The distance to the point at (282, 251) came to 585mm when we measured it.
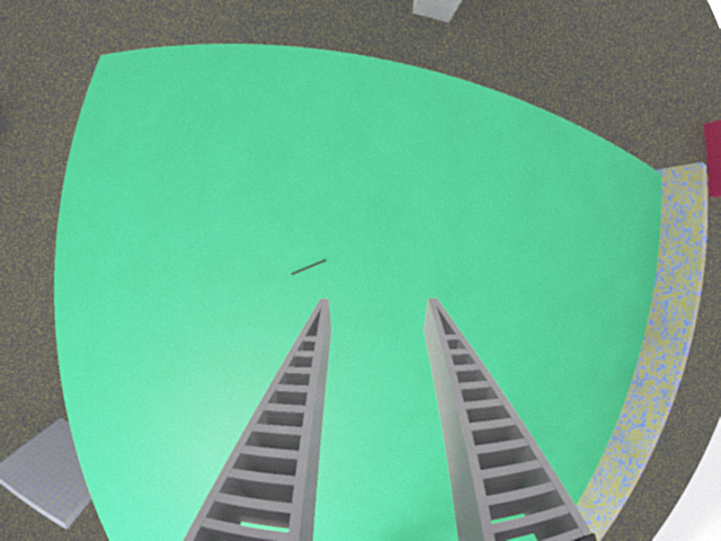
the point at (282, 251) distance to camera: 585mm.
